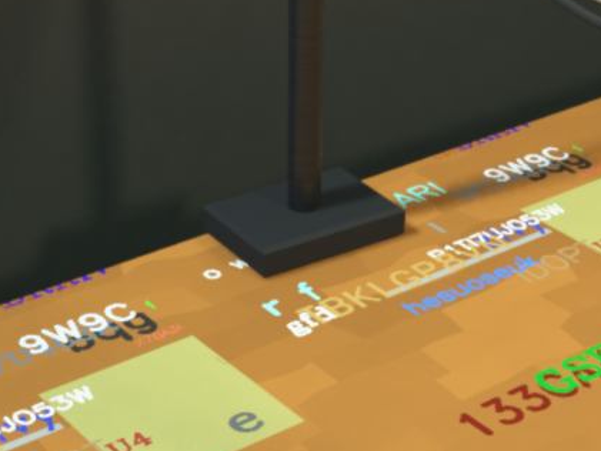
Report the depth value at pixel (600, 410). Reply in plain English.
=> 641 millimetres, roughly.
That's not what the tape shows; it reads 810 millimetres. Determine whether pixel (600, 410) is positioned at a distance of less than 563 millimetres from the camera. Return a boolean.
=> false
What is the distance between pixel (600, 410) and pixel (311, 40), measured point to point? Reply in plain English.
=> It comes to 247 millimetres.
